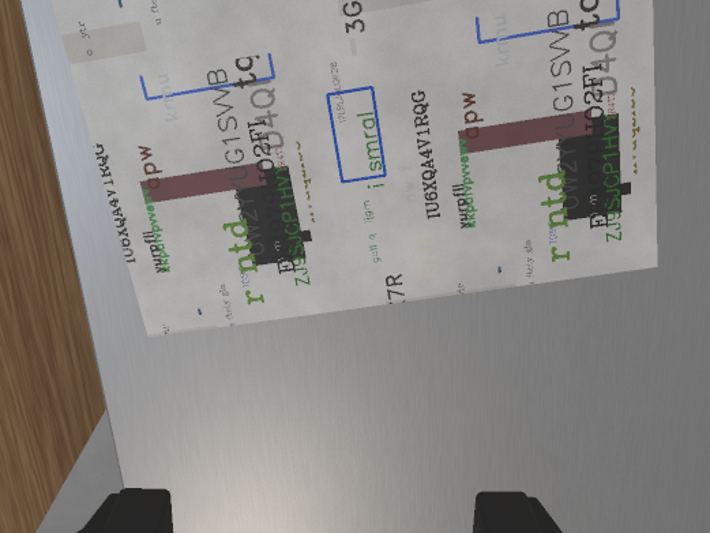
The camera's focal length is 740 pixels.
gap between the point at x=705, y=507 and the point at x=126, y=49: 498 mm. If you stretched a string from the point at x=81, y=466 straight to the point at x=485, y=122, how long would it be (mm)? 1503 mm
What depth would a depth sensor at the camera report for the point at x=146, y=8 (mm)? 409 mm
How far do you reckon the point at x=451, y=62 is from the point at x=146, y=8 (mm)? 176 mm
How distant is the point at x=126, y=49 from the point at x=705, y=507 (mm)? 498 mm
